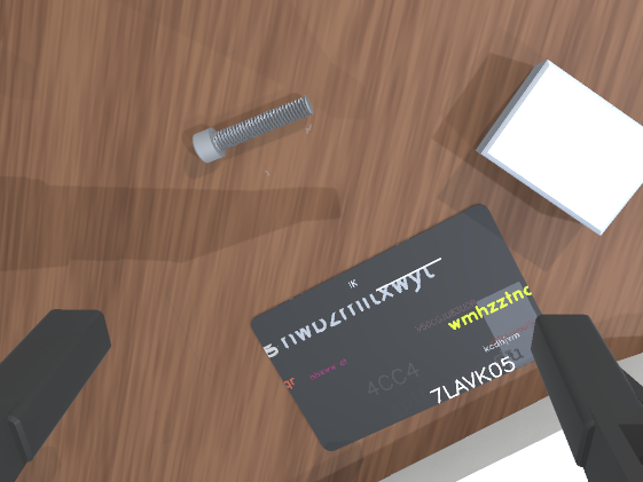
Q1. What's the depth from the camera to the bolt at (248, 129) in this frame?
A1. About 6.5 in

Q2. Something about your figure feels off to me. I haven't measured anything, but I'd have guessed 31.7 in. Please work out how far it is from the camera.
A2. About 6.5 in

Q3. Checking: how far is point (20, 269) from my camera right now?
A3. About 7.8 in

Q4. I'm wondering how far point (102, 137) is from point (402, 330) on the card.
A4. About 4.5 in

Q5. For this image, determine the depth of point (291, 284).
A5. About 7.1 in

